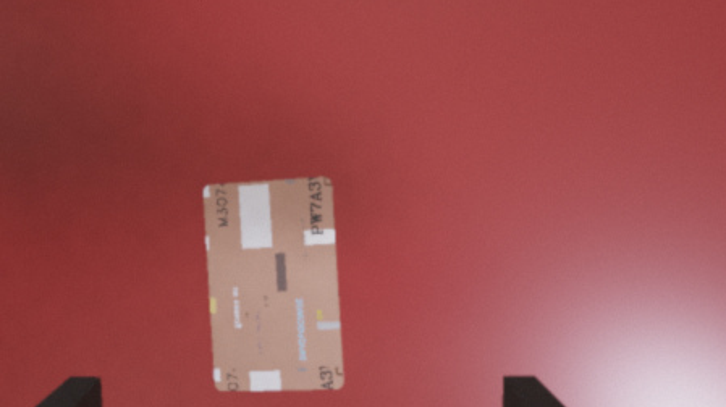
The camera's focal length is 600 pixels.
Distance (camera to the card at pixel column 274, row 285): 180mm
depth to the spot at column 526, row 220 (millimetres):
175
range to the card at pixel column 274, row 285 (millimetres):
180
